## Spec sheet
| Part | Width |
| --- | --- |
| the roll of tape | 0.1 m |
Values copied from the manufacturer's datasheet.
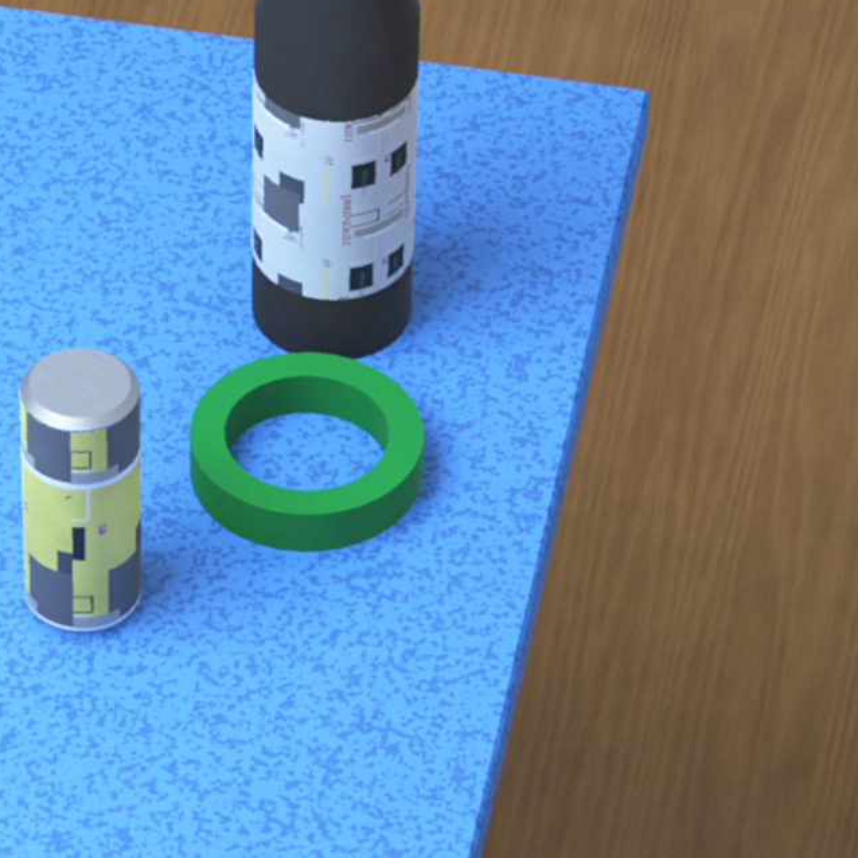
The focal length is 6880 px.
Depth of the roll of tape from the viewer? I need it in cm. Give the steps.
True size: about 10.0 cm (as stated)
Edge pixels: (190, 451), (422, 451)
Apparent size = 422 - 190 = 232 px
Distance = focal length * true size / apparent size = 6880 * 10.0 / 232 = 296.6 cm
